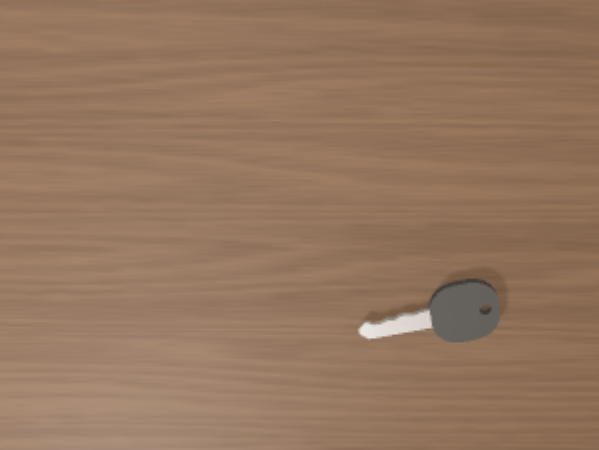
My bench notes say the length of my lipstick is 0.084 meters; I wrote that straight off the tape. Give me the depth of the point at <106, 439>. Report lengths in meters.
Maybe 0.259 meters.
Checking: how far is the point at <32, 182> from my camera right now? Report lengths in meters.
The camera is 0.214 meters from the point at <32, 182>.
